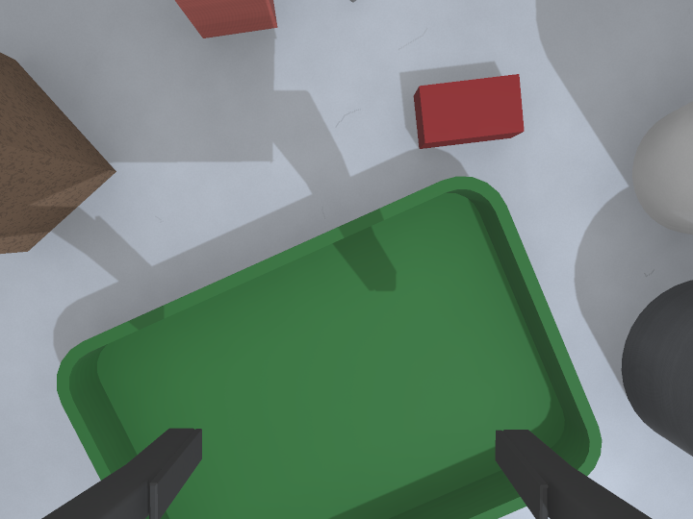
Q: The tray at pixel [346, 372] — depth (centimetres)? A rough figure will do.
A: 23
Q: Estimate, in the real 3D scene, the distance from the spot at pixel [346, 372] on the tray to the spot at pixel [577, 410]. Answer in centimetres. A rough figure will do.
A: 11
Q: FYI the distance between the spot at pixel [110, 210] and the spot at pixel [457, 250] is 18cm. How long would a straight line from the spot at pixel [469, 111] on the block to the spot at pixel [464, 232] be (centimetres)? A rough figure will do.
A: 6
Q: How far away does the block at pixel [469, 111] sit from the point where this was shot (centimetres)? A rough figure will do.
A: 21
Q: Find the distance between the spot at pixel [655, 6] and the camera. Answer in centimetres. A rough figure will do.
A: 23
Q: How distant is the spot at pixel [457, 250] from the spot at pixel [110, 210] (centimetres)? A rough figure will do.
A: 18
